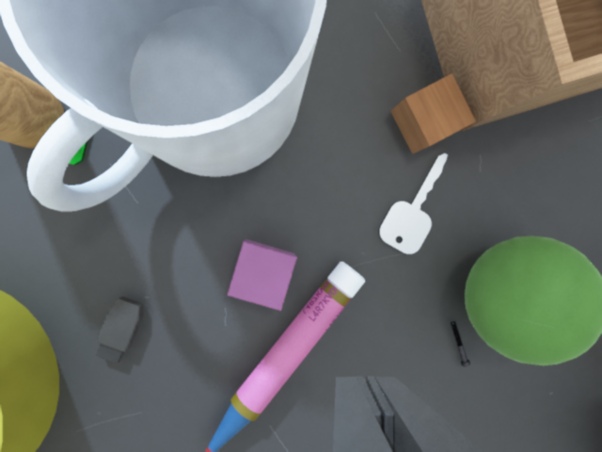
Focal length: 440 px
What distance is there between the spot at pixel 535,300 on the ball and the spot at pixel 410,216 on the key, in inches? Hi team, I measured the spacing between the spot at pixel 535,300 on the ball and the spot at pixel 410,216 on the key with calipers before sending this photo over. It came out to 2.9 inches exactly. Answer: 2.9
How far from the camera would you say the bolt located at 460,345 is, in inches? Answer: 9.3
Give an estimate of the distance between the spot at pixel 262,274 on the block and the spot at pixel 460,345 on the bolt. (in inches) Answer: 4.5
